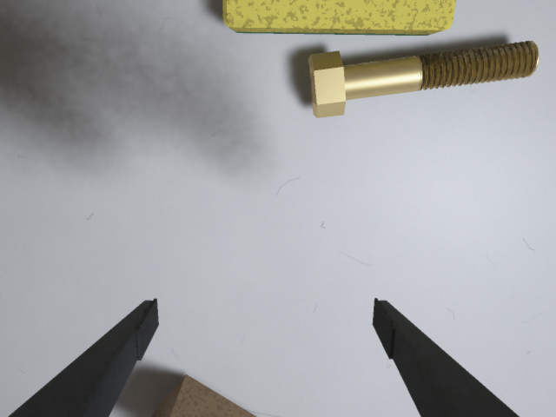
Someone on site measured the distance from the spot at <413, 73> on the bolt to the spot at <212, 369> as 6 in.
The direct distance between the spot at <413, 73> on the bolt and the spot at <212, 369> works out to 6 in.
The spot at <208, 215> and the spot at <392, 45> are 4 in apart.
